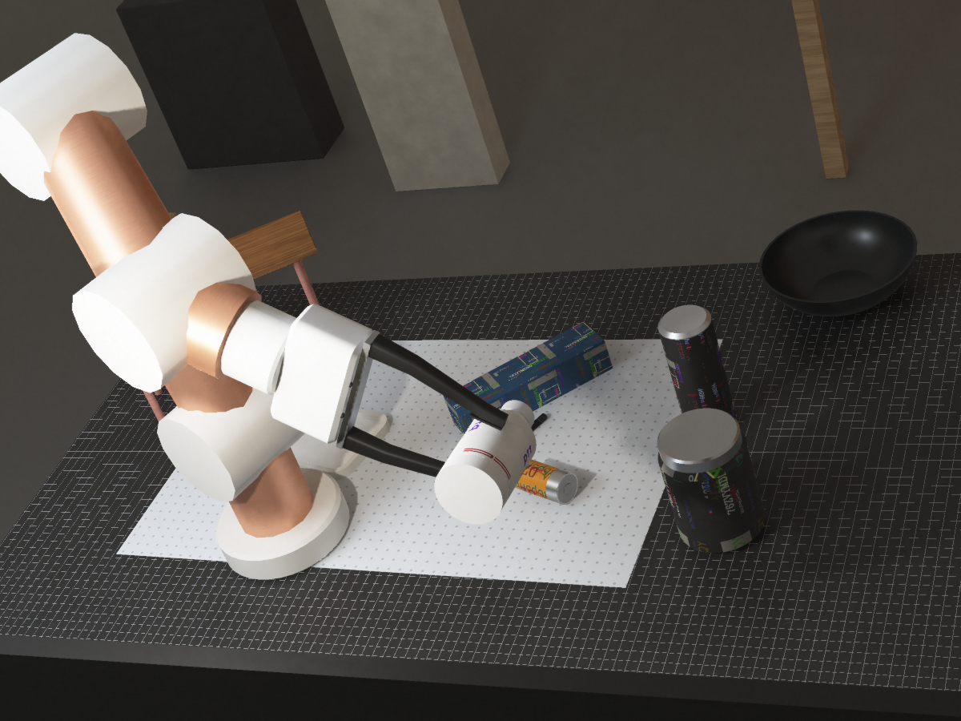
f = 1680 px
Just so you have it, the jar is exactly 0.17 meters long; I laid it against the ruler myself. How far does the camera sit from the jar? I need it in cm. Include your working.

Physical size = 17.0 cm (your figure)
Opposite edges: (691, 410), (728, 550)
Size in the image = sqrt((728 - 691)^2 + (550 - 410)^2) = 145 px
Distance from the camera = focal length * physical size / size in the image = 1680 * 17.0 / 145 = 197.0 cm
